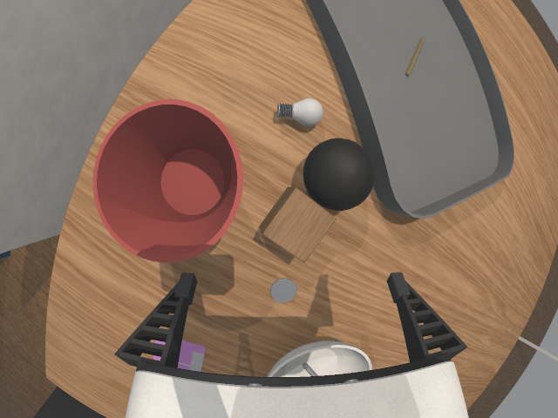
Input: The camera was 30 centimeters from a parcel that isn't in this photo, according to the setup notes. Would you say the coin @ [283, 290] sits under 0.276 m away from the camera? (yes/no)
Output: Yes.
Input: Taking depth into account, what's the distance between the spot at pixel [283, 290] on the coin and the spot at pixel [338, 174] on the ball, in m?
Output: 0.119
